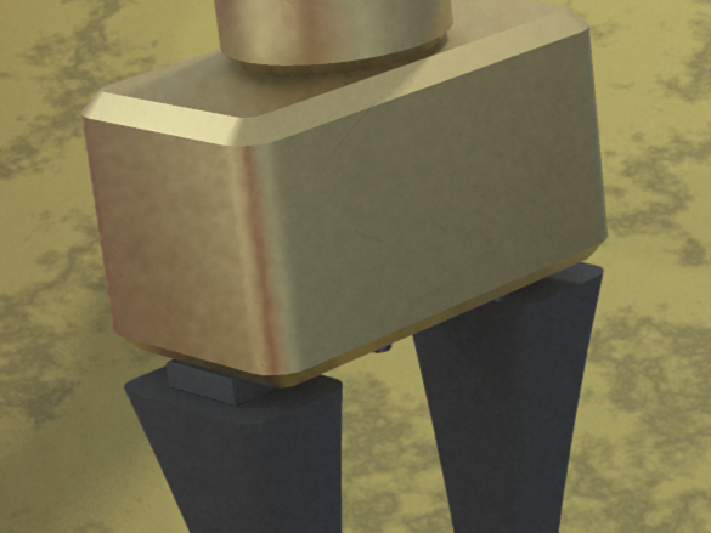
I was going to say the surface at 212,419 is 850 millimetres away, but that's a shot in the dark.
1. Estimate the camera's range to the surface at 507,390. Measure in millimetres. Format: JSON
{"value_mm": 634}
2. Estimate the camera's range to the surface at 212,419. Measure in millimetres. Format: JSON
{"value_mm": 581}
